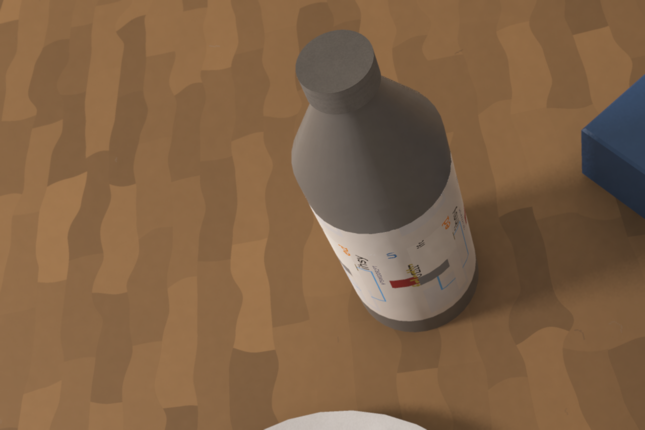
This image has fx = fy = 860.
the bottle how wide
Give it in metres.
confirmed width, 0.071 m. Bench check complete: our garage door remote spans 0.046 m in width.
0.071 m
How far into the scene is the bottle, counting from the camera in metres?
~0.382 m
